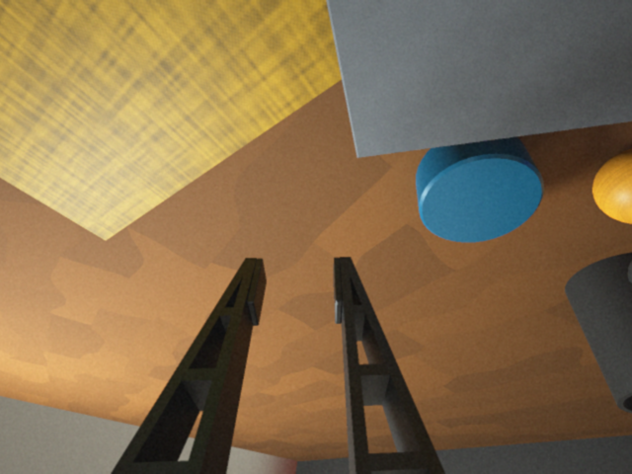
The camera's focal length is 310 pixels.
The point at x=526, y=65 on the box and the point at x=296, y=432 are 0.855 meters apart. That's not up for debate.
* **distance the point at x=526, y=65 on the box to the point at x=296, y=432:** 0.855 meters
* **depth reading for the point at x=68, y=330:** 0.436 meters
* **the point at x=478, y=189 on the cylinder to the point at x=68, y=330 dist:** 0.518 meters
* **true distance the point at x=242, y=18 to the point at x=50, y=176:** 0.178 meters
